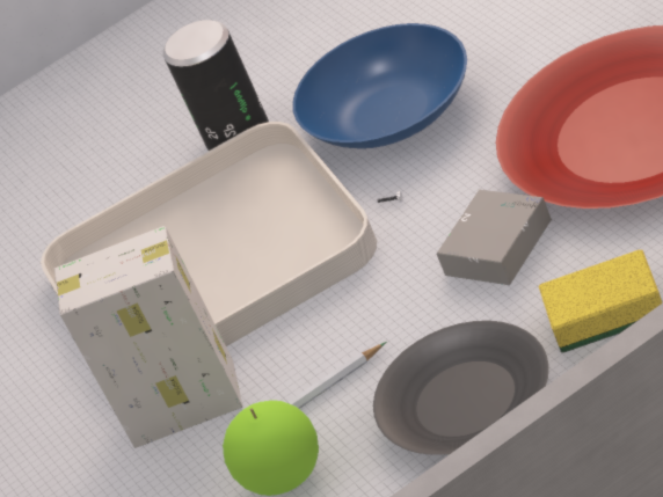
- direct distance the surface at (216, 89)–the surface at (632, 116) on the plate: 0.39 m
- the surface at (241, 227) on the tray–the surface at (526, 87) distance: 0.29 m
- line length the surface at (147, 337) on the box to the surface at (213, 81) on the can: 0.36 m
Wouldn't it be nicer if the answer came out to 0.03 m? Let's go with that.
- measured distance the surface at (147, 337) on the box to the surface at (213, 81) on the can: 0.36 m
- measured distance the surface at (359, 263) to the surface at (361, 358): 0.13 m
